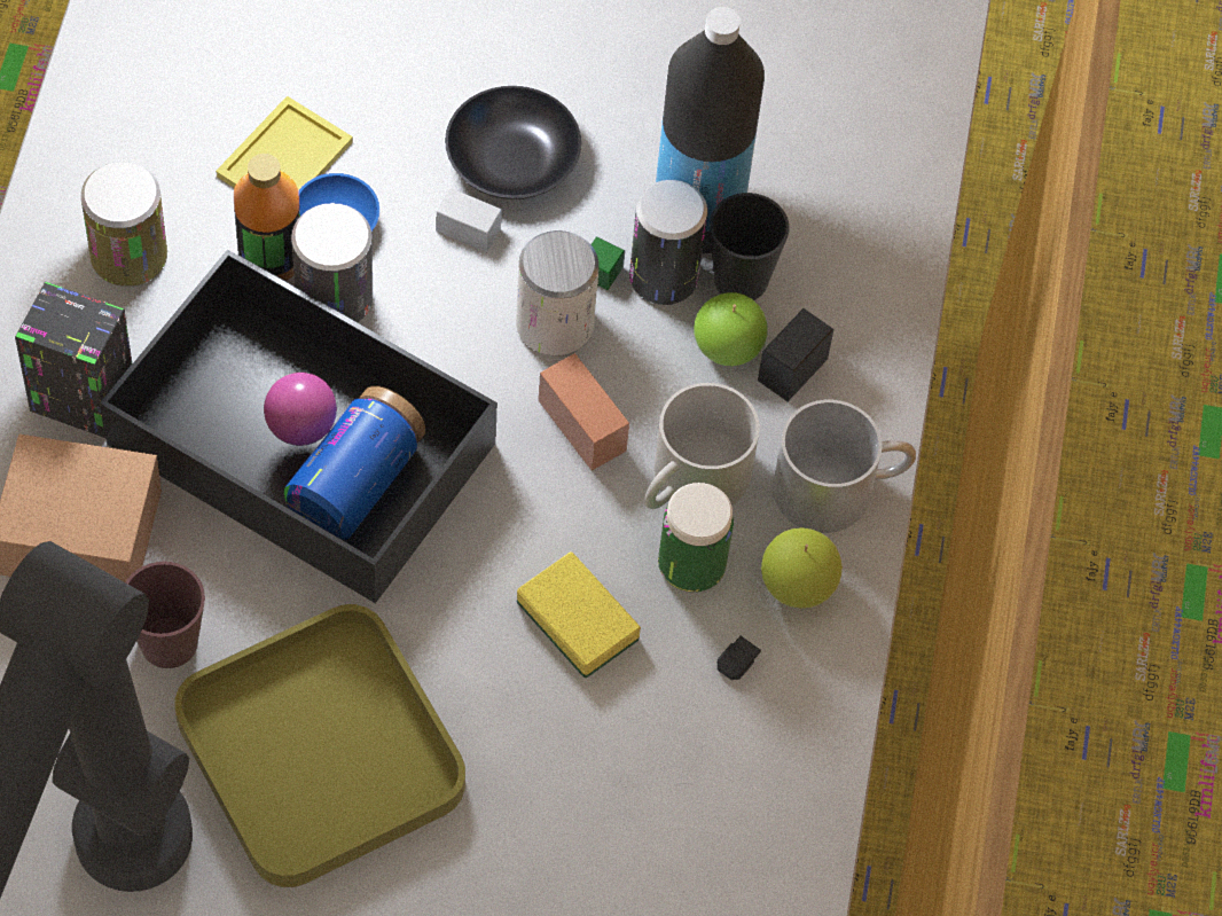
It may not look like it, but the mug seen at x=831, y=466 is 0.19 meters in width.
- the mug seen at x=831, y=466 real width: 0.19 meters
